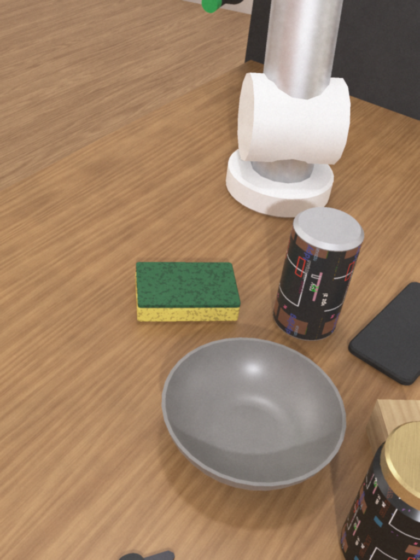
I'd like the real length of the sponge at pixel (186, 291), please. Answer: 103 mm
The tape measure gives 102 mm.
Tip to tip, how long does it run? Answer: 102 mm
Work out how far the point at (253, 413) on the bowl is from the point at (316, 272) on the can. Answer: 138 mm
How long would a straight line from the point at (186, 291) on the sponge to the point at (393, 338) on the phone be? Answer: 212 mm
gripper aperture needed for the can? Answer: 63 mm
